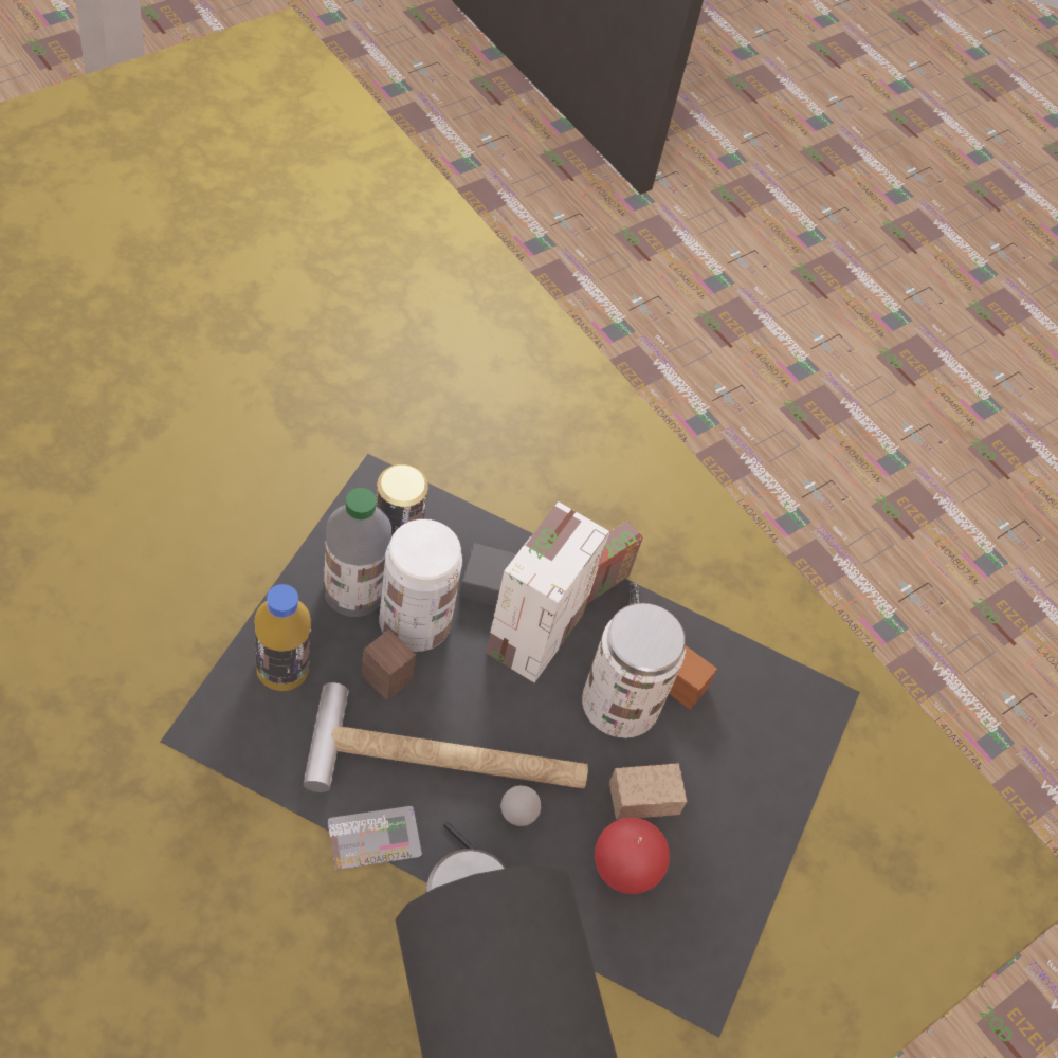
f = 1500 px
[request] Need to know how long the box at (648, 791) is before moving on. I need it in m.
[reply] Approximately 0.07 metres
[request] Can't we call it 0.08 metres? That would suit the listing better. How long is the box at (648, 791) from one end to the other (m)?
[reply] Approximately 0.07 metres
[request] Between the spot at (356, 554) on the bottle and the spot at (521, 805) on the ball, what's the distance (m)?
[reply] Approximately 0.3 metres
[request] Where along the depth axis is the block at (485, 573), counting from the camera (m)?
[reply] Approximately 1.63 metres
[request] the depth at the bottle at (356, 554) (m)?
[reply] Approximately 1.52 metres
